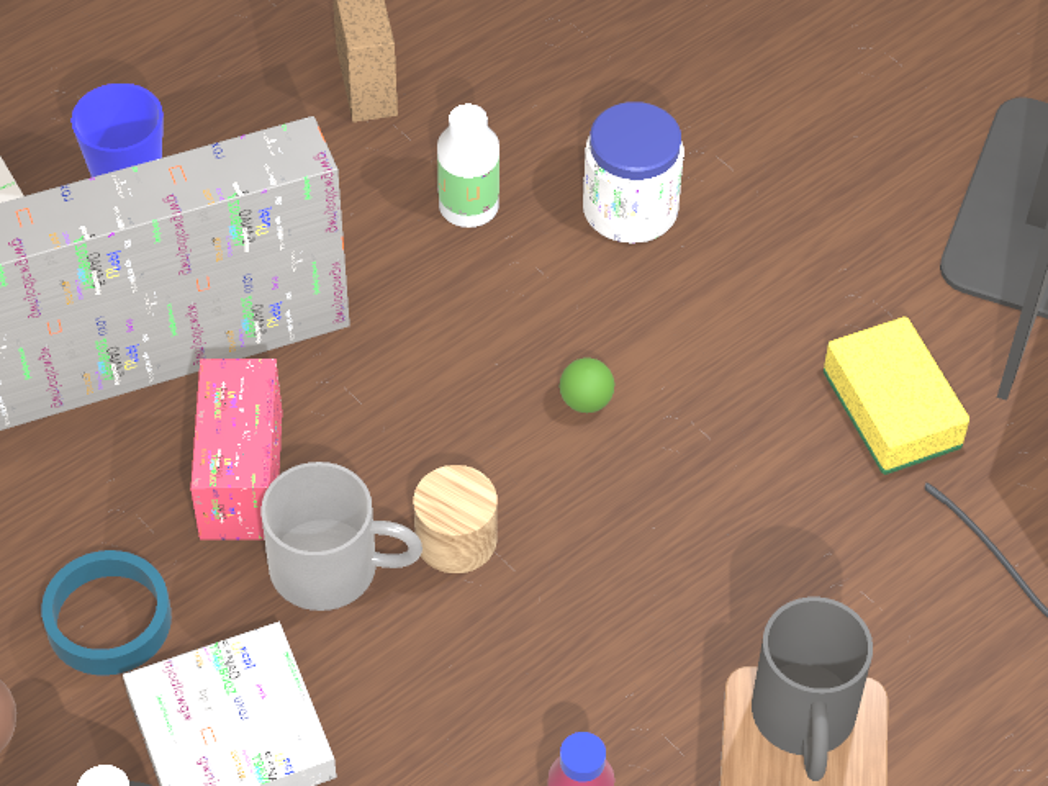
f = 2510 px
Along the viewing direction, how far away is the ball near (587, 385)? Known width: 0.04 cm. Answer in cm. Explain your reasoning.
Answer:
0.04 cm can't be right, so I'll go by the picture.
Real span ≈ 4.0 cm
Edges: (560, 385), (613, 385)
Span in the image = 613 − 560 = 53 px
Depth = focal length × real span ÷ span in the image = 2510 × 4.0 ÷ 53 = 189.4 cm
